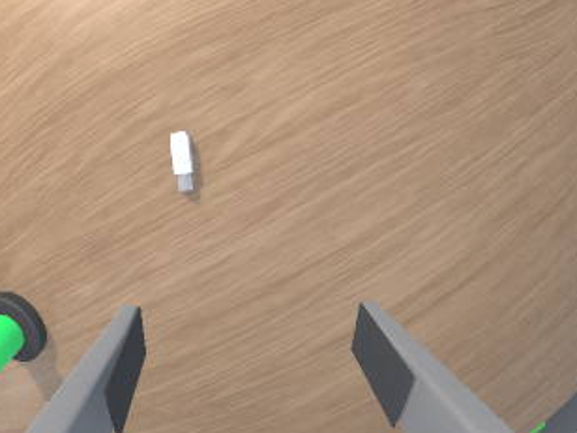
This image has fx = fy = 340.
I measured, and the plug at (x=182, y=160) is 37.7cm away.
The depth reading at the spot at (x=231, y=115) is 39cm.
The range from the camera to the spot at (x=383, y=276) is 47.7cm.
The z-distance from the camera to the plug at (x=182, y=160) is 37.7cm.
